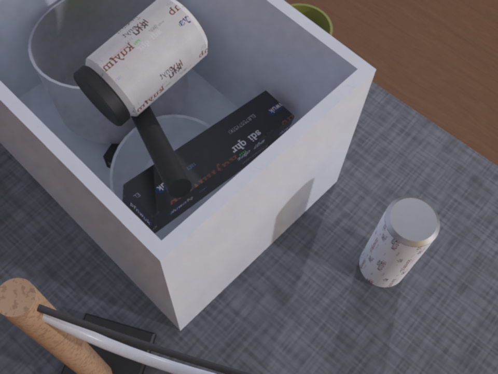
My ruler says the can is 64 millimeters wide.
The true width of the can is 64 millimeters.
